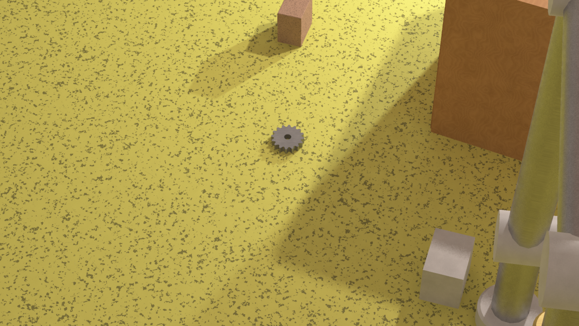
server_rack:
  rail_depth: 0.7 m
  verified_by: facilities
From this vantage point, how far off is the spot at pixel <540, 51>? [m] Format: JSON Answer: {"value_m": 1.88}
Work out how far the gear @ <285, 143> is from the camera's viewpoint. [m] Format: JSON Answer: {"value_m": 2.05}
